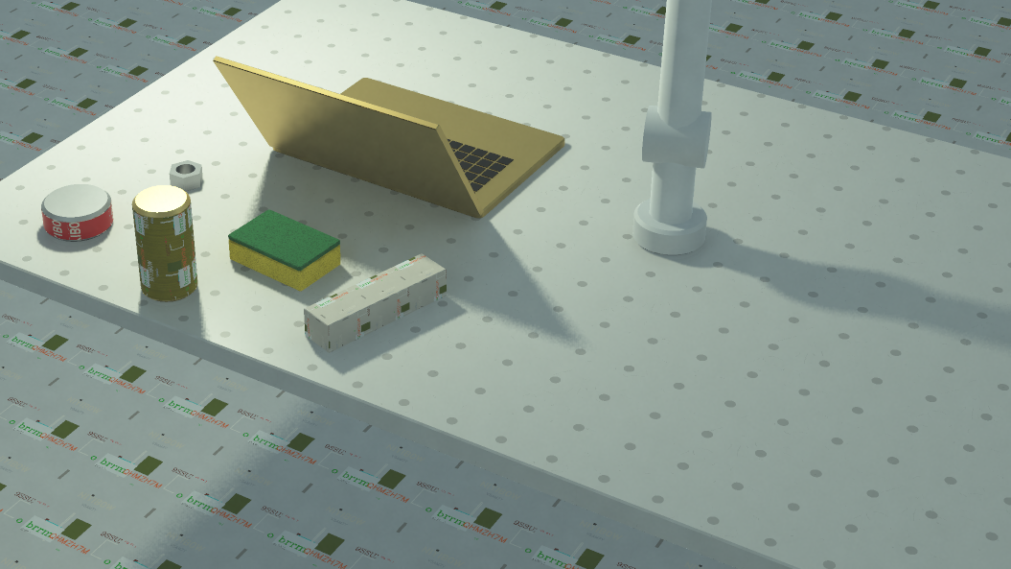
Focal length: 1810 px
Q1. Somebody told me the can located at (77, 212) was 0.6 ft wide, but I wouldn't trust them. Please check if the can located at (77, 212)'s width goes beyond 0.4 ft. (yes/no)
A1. no

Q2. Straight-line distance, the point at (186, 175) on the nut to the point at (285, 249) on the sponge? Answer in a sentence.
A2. I'd say 0.8 ft.

